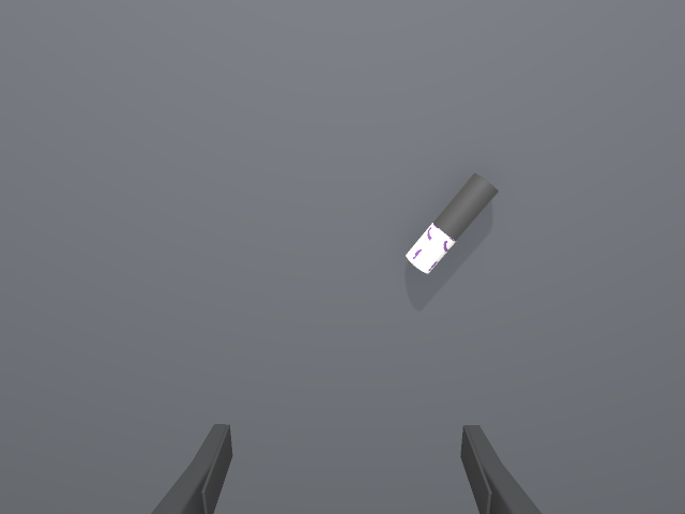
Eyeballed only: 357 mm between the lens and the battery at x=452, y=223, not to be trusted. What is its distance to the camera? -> 266 mm.
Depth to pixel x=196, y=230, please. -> 287 mm.
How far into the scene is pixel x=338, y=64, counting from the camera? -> 255 mm.
